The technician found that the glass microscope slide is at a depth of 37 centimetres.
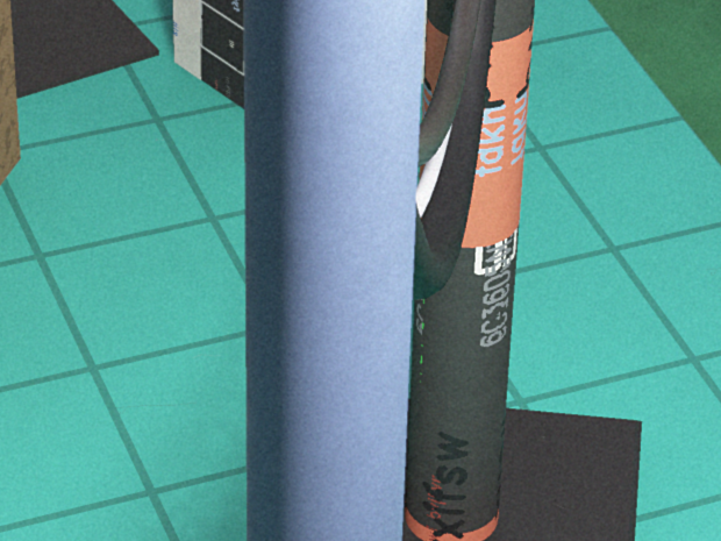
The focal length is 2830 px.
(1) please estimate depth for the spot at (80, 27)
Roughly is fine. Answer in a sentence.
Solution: The z-distance from the camera to the spot at (80, 27) is 102 centimetres.
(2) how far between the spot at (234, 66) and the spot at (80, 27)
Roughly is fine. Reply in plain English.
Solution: Straight-line distance, the spot at (234, 66) to the spot at (80, 27): 7 centimetres.
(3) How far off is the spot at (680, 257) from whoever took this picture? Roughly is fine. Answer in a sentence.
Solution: In camera coordinates, the spot at (680, 257) has a depth of 92 centimetres.
